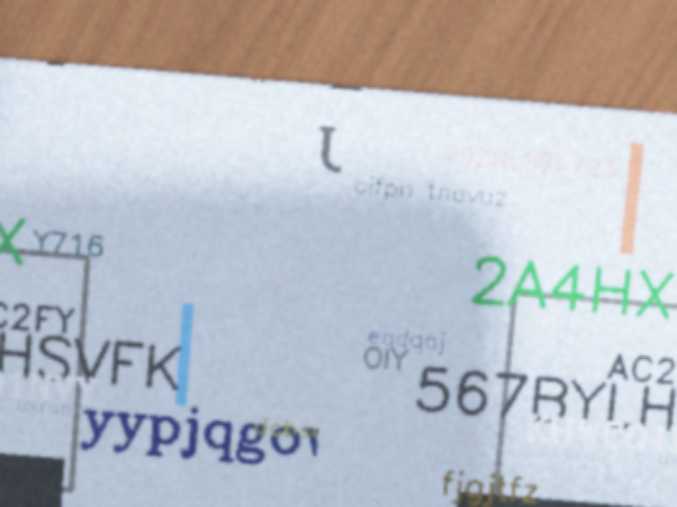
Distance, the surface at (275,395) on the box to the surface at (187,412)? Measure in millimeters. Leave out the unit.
20
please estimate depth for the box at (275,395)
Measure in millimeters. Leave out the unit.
244
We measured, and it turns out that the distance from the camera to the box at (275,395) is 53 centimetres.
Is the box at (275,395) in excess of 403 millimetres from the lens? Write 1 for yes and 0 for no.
1
